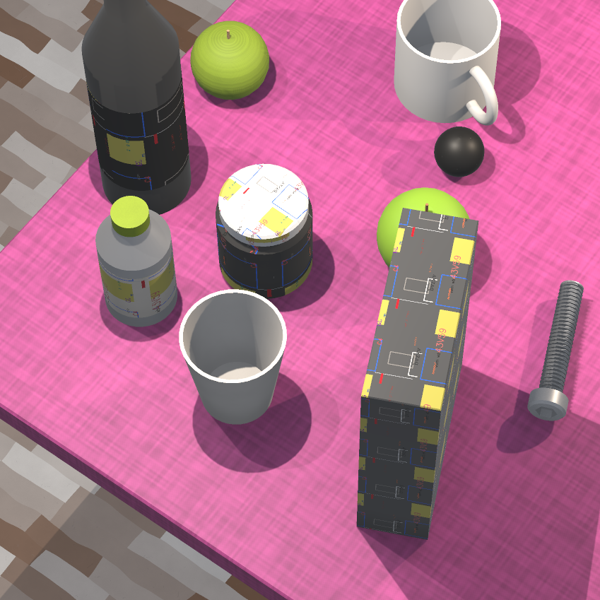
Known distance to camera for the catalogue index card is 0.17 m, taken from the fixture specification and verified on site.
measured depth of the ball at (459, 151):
1.8 m.
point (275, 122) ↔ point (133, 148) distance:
0.2 m.
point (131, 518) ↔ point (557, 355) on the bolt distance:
0.9 m.
